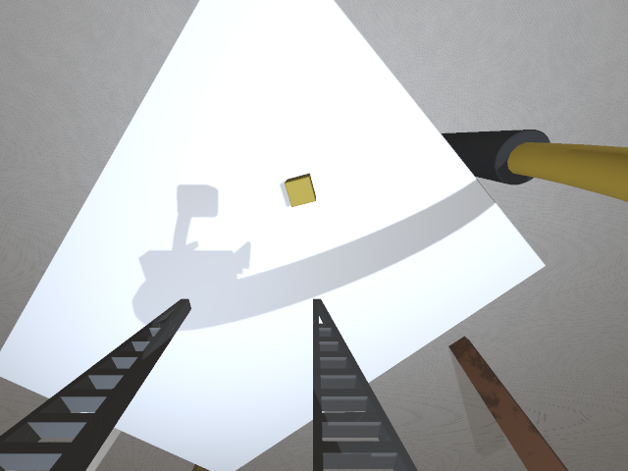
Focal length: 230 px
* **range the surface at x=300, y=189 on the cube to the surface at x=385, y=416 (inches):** 14
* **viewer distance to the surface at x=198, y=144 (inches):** 16
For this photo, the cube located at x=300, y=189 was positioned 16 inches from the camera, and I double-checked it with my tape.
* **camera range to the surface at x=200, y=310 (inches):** 22
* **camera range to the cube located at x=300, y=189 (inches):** 16
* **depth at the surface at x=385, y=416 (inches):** 3
